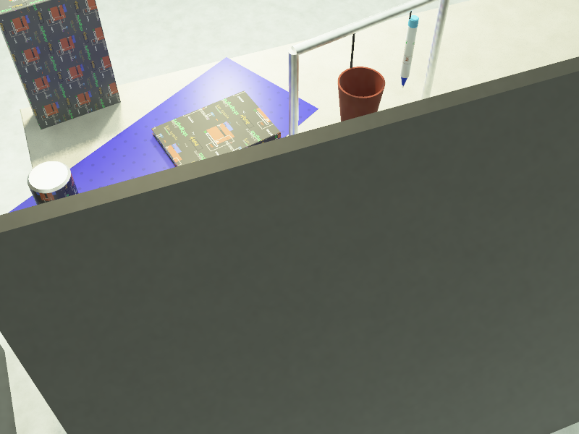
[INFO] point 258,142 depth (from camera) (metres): 1.38
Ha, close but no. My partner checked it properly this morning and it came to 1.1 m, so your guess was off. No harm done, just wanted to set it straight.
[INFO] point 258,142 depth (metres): 1.1
